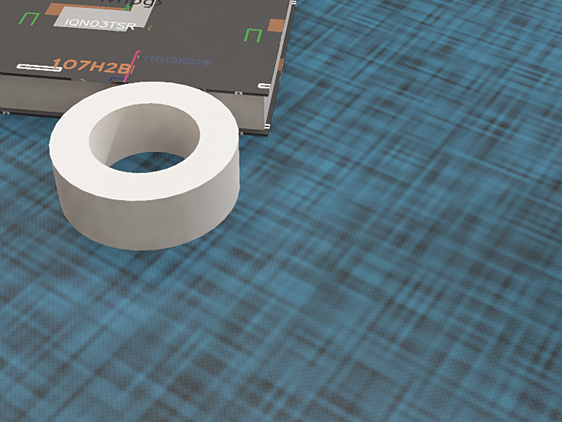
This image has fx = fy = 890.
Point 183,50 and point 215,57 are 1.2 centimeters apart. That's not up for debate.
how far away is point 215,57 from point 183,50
1.2 centimeters
